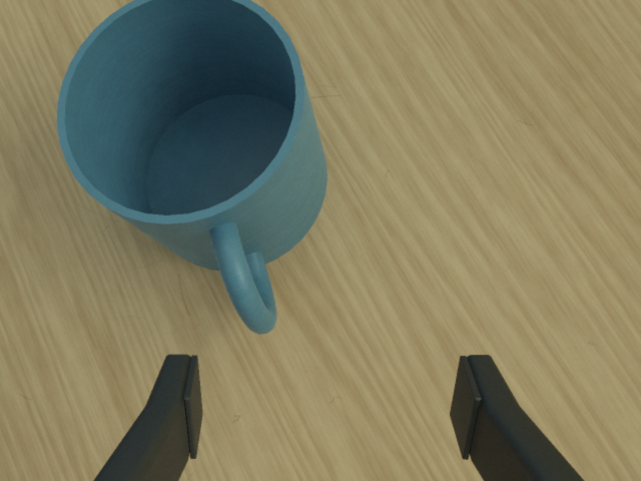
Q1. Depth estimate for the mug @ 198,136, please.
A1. Approximately 31.3 cm.

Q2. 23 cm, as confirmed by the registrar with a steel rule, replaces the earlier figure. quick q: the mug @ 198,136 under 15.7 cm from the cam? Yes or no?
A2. No

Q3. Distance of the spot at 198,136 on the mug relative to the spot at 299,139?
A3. 7.6 cm

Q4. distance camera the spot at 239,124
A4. 22.9 cm from the camera.

